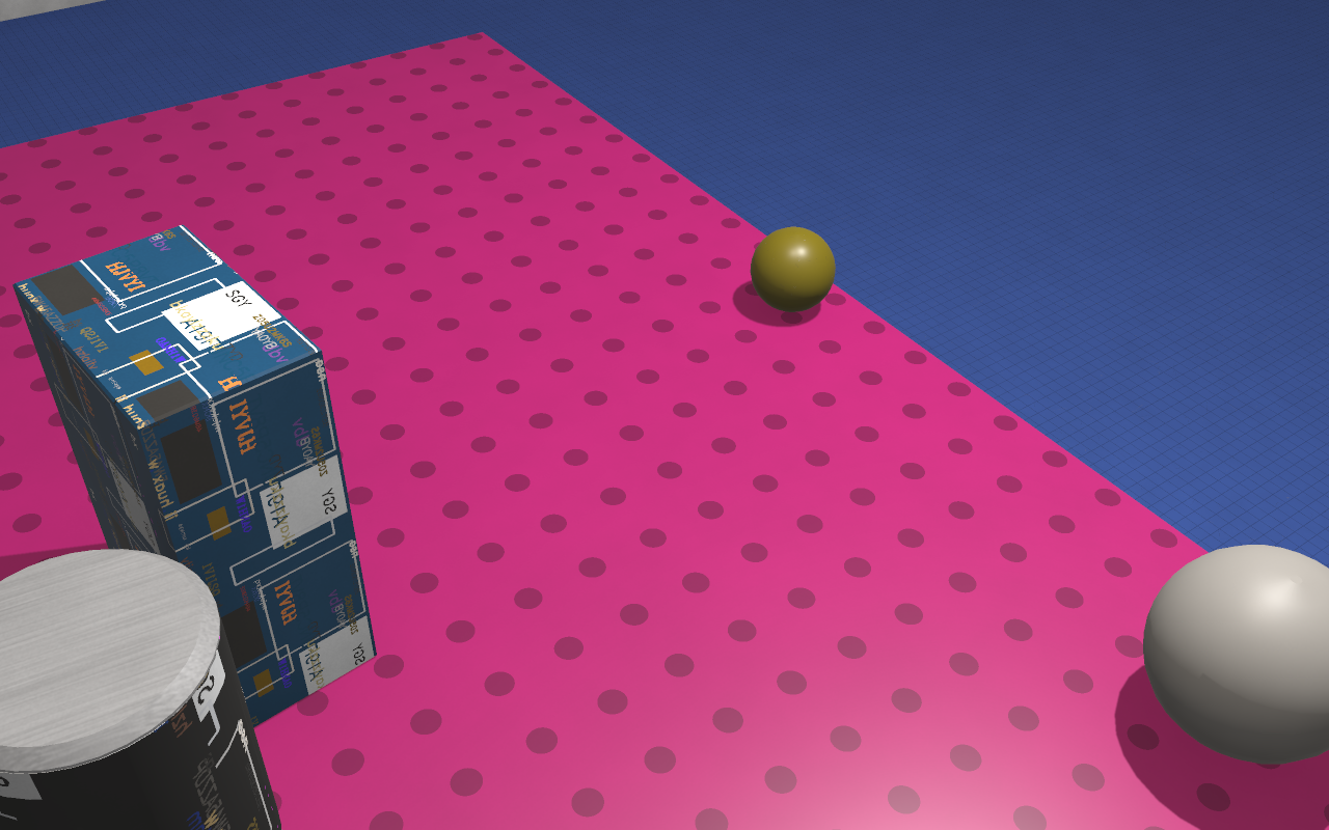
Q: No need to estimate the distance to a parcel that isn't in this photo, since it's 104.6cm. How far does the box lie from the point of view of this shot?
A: 36.5cm
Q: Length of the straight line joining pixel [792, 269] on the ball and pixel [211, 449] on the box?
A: 32.6cm
